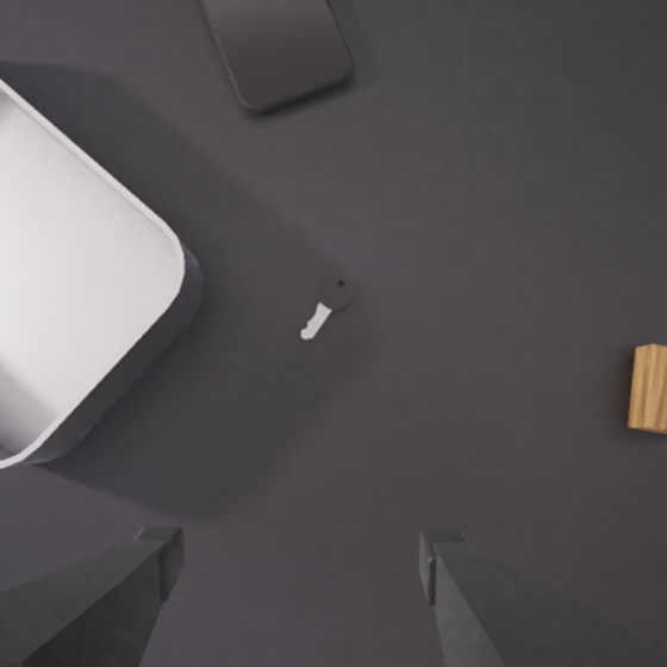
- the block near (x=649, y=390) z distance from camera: 316 millimetres
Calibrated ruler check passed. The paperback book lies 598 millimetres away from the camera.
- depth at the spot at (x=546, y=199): 352 millimetres
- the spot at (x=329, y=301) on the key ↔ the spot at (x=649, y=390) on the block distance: 179 millimetres
